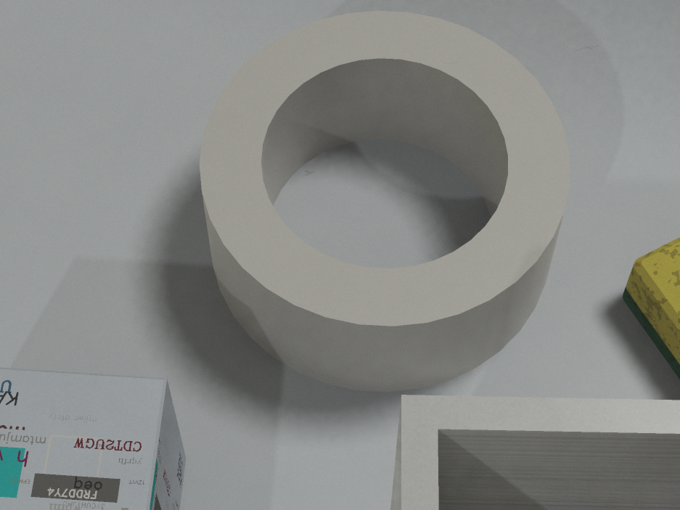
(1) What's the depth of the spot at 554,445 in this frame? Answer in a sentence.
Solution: In camera coordinates, the spot at 554,445 has a depth of 36 centimetres.
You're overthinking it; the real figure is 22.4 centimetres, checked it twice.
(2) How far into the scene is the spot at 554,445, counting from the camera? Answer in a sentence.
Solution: The spot at 554,445 has a depth from the camera of 22.4 centimetres.
